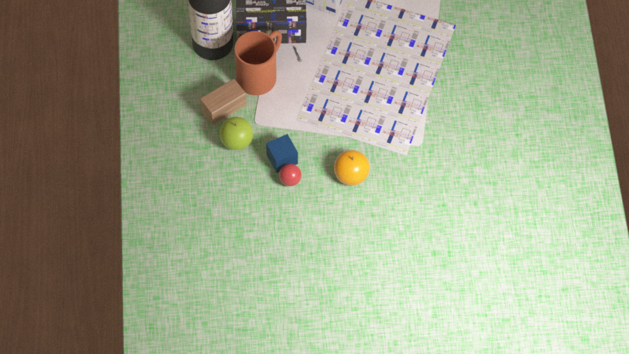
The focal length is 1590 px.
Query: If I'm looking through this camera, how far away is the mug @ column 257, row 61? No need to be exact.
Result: It's roughly 292 cm from the lens.
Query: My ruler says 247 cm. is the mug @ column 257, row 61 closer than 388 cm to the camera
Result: Yes
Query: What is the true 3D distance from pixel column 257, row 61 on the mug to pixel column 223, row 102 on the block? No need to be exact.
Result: 11 cm
